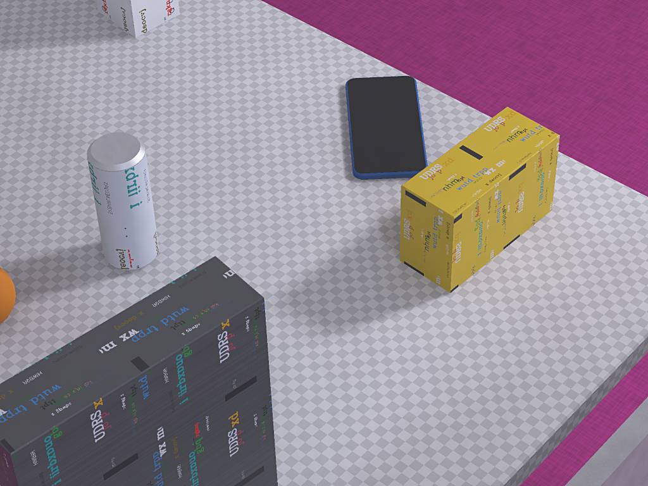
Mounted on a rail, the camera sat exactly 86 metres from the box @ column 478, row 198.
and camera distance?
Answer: That 86 metres doesn't fit this picture. I'd estimate 1.42 metres.
